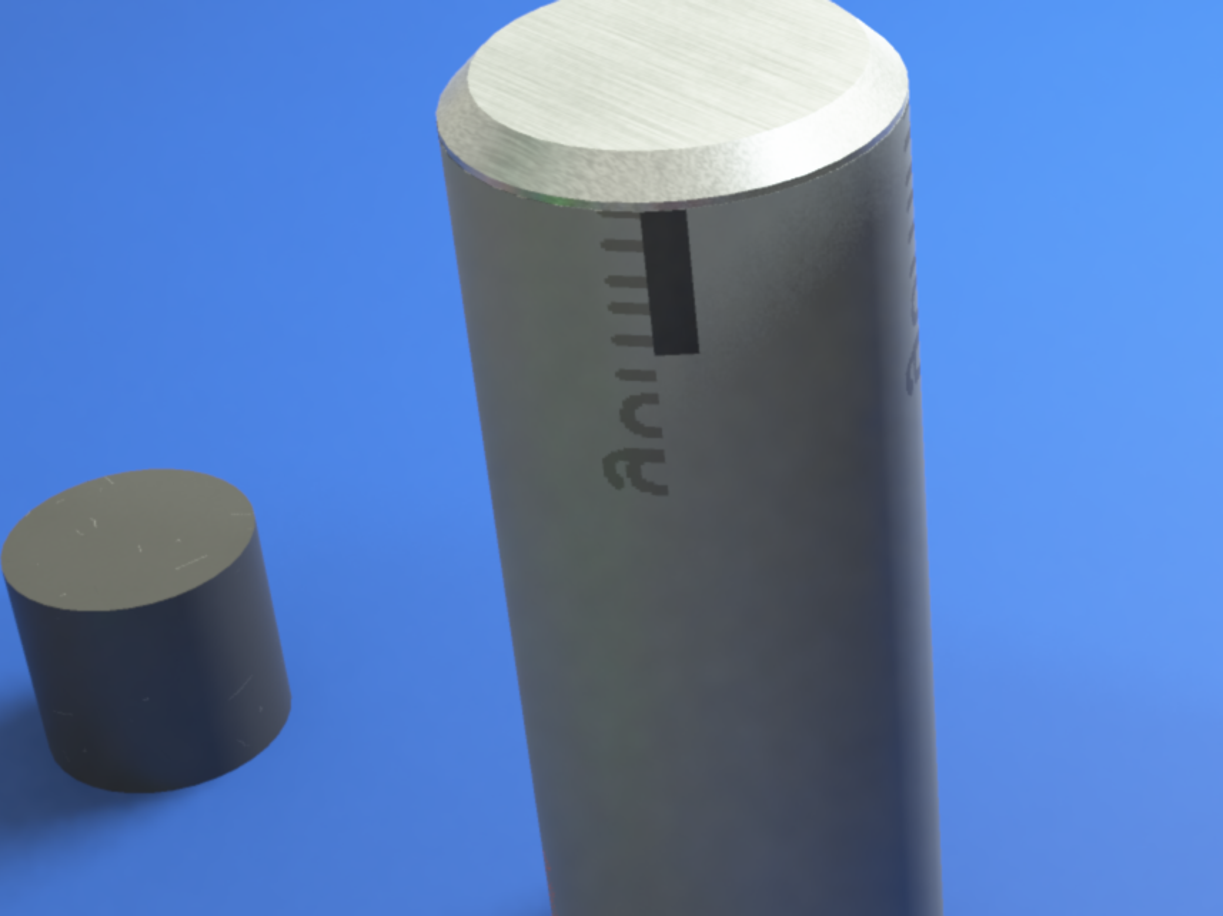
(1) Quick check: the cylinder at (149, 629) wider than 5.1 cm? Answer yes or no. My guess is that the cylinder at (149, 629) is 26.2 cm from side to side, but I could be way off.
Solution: no
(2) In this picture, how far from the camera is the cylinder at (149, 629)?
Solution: 41.6 cm
